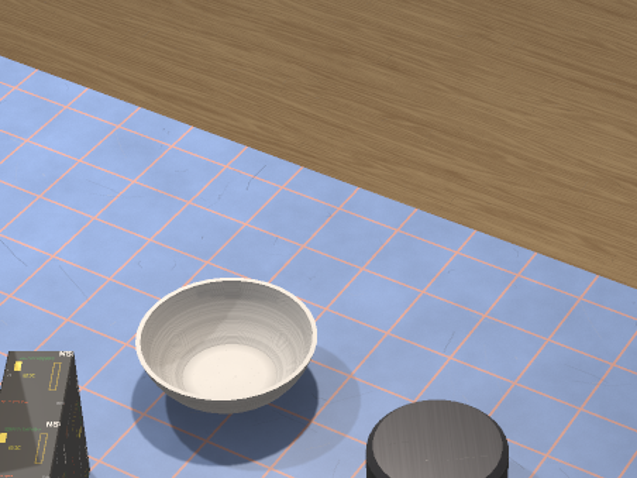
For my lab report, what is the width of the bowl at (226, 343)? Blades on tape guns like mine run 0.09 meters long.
Approx. 0.11 meters
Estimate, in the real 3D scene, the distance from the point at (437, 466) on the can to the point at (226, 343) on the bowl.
Approx. 0.2 meters
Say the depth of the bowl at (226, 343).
Approx. 1.37 meters
